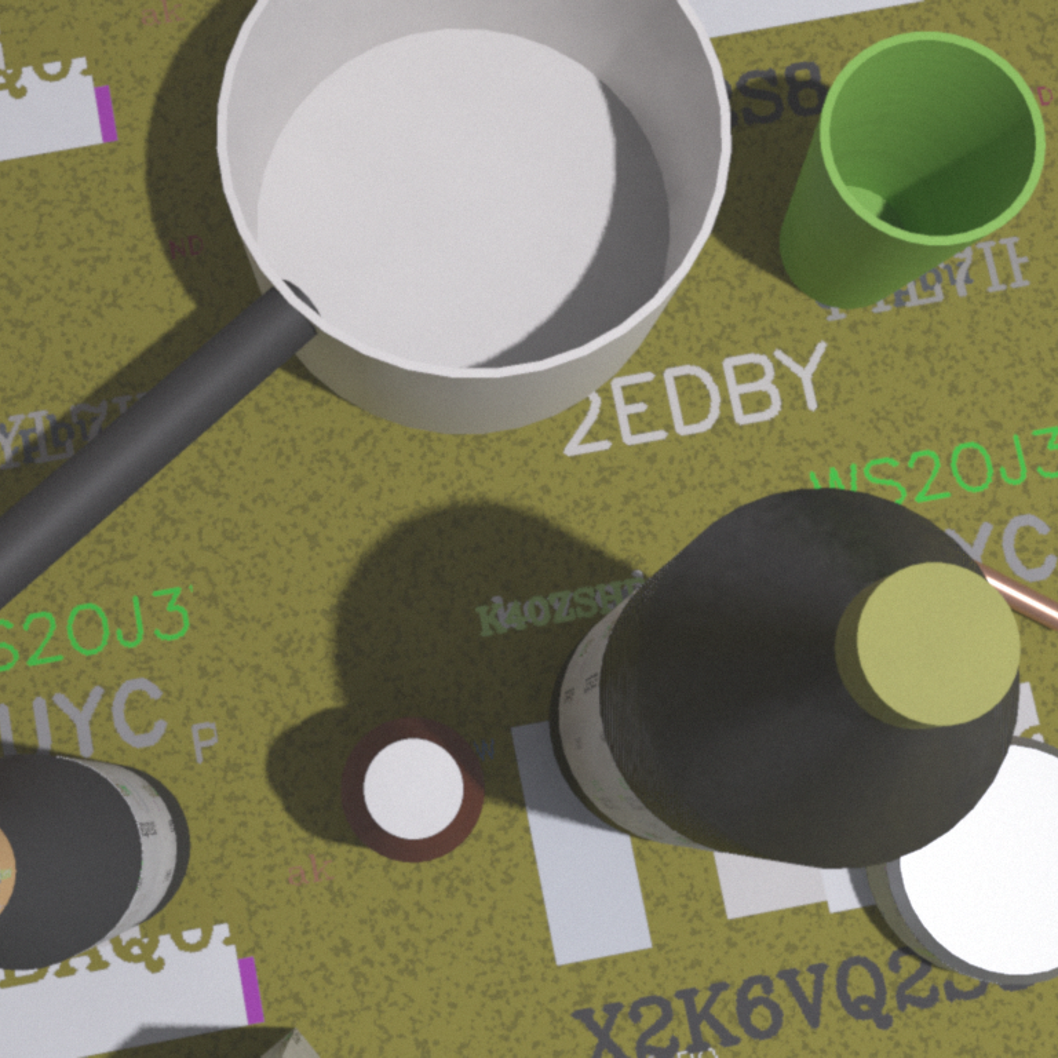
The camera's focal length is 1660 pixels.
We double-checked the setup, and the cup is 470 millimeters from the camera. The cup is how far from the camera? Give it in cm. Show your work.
Depth = 47.0 cm (from the question)
Answer: 47.0 cm
